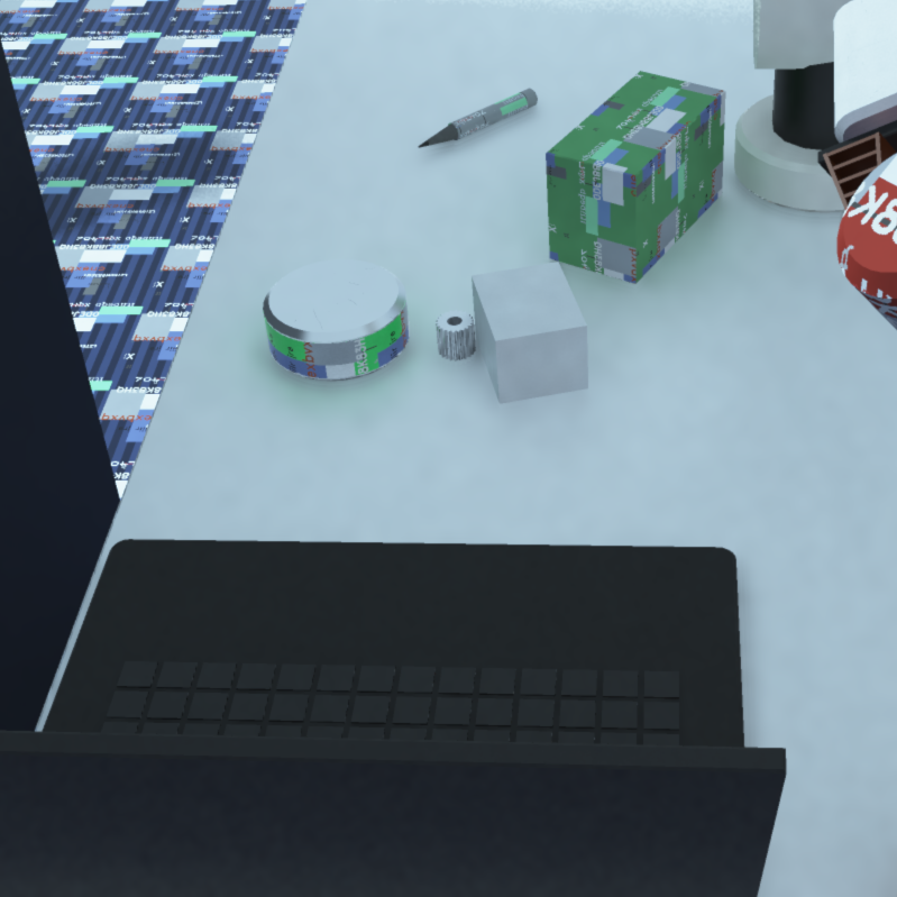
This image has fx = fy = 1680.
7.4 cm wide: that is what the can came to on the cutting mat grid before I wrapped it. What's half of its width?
3.7 cm

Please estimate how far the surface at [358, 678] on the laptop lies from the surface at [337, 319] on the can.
around 23.6 cm

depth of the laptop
around 70.4 cm

